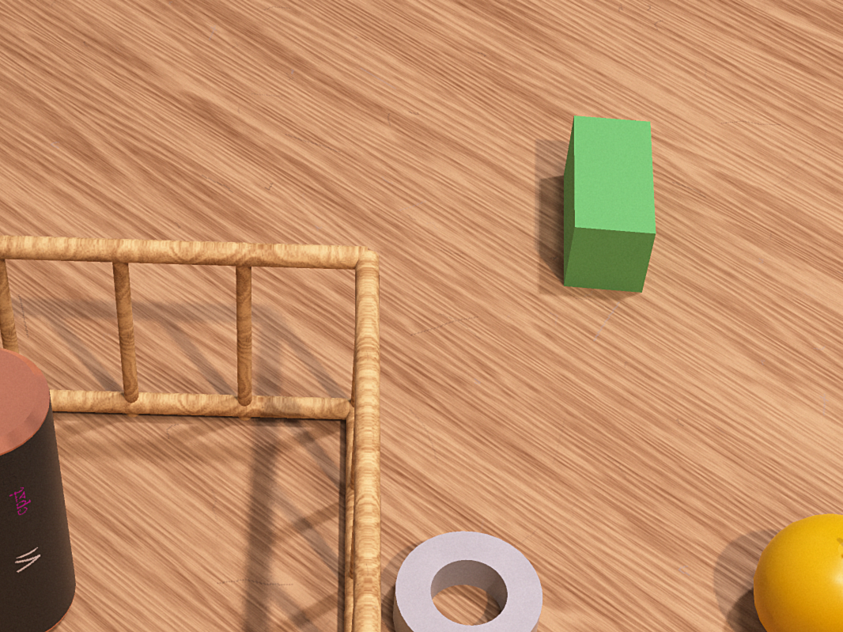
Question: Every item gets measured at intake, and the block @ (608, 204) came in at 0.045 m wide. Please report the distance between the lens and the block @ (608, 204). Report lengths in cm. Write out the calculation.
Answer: True size ≈ 4.5 cm (given)
Endpoints: (564, 204), (654, 204)
Size in the image = 654 - 564 = 90 px
Focal length ≈ 1810 px
Depth = focal length × true size / size in the image = 1810 × 4.5 / 90 = 90.5 cm
